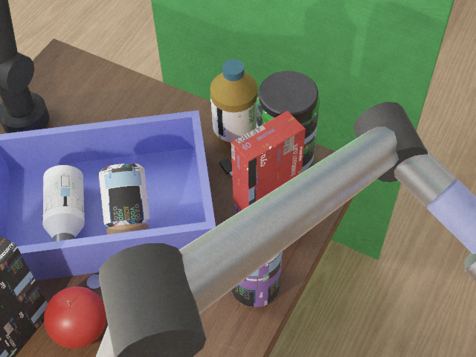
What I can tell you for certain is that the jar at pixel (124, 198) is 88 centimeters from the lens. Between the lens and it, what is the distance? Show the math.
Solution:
Distance = 88.0 cm (your figure)
There's nothing to calculate: the depth is 88.0 cm.
